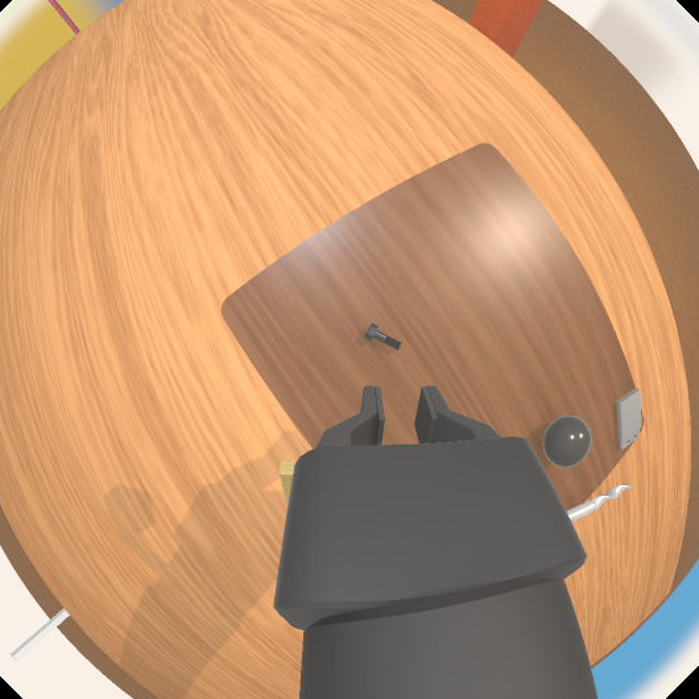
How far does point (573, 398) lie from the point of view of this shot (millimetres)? 196 millimeters.
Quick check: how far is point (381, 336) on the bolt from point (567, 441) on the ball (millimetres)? 151 millimeters.
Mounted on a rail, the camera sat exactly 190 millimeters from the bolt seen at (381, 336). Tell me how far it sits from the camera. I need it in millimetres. 190 millimeters.
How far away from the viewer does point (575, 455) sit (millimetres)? 159 millimeters.
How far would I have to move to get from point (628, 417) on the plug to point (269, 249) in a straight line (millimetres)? 352 millimeters.
